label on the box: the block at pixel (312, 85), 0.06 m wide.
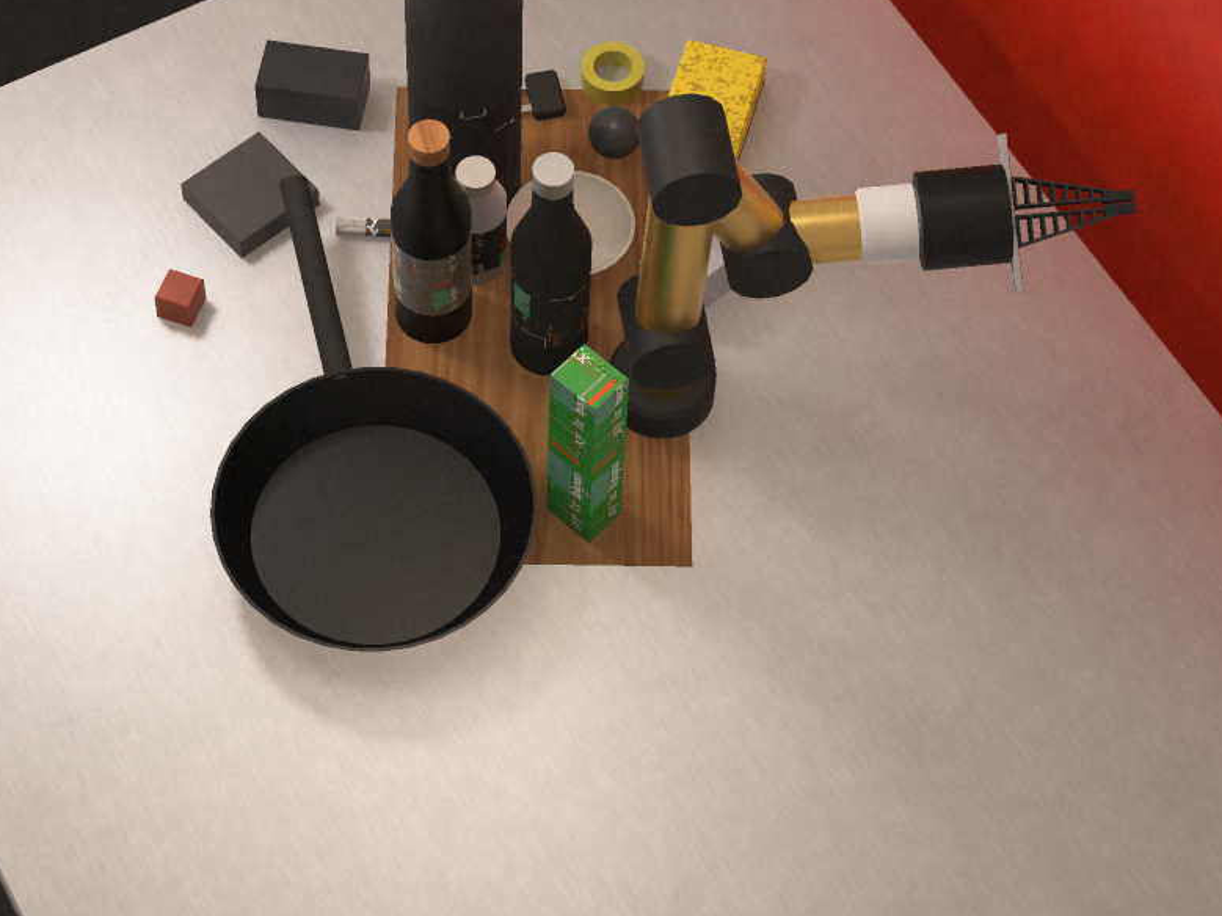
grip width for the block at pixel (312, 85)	0.06 m
